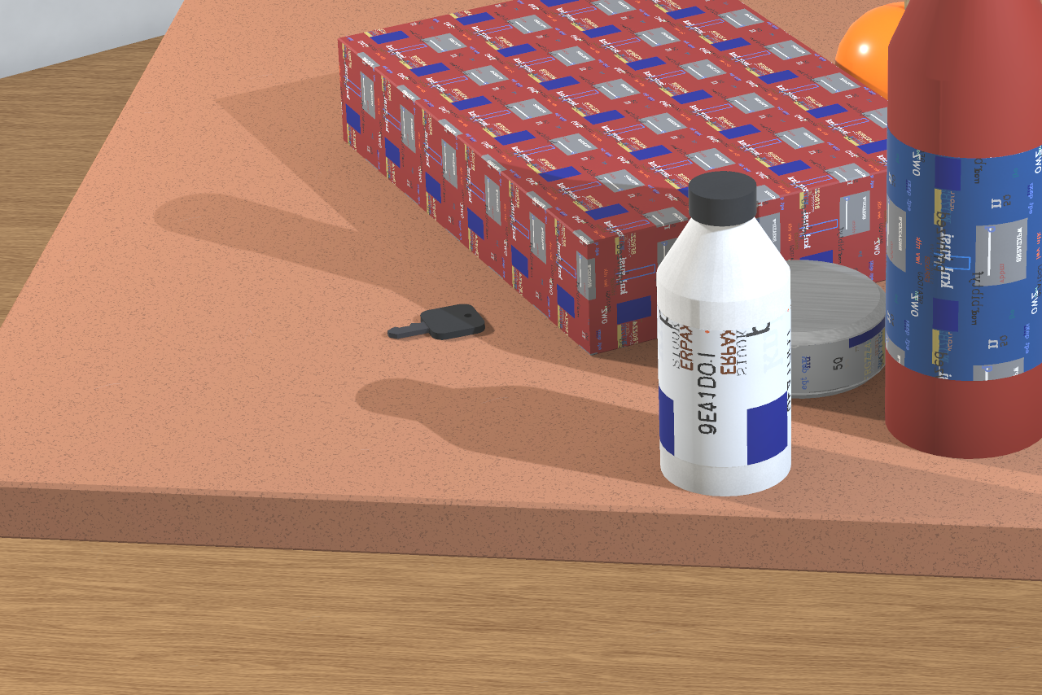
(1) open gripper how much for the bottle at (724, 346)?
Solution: 0.06 m
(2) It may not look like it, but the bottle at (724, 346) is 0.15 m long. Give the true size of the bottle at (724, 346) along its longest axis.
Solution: 0.15 m
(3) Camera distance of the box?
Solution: 2.06 m
